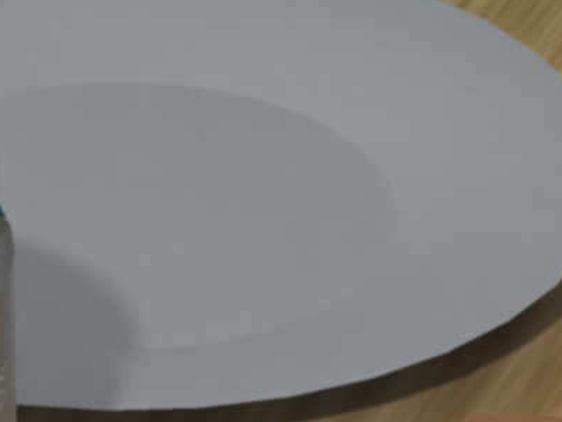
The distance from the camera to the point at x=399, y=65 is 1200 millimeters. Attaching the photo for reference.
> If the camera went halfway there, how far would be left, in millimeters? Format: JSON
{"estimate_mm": 600}
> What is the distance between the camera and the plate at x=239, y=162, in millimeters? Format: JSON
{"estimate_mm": 1175}
